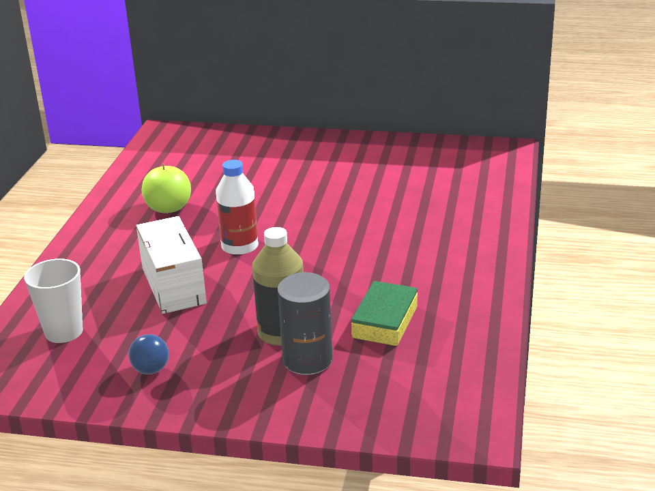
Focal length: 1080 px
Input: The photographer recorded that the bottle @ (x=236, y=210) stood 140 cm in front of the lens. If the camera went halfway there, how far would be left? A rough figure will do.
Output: 70 cm
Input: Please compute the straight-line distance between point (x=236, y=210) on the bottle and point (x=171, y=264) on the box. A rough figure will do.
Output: 15 cm
